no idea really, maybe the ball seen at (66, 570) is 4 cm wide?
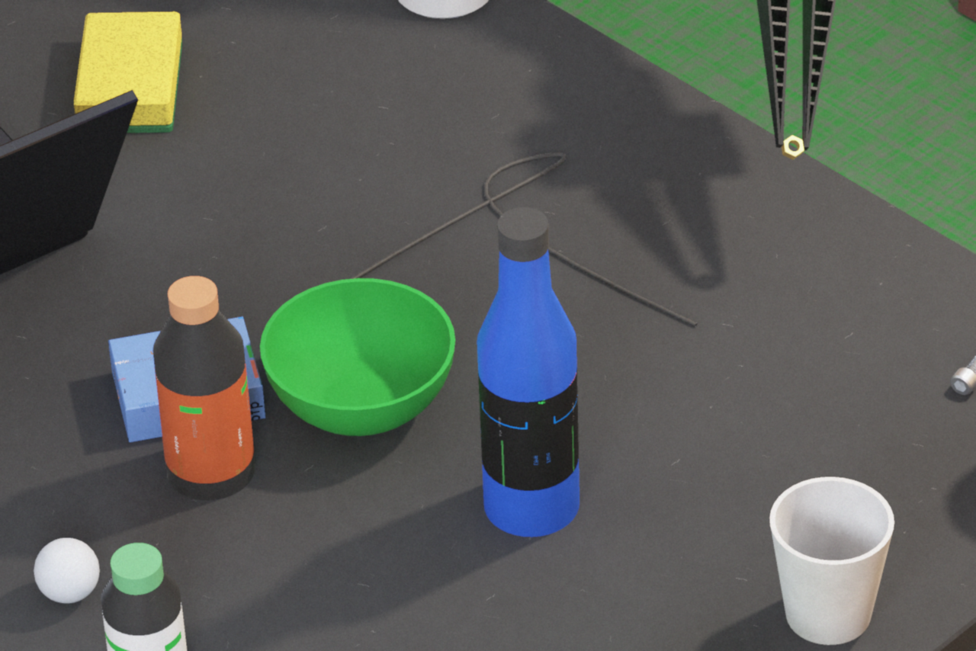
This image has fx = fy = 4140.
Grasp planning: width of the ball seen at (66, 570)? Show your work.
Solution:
Depth ≈ 252.3 cm
Edge pixels: (43, 593), (89, 547)
Size in pixels = √((89 - 43)² + (593 - 547)²) = 65 px
True size = depth × size in pixels / focal length = 252.3 × 65 / 4140 = 4.0 cm
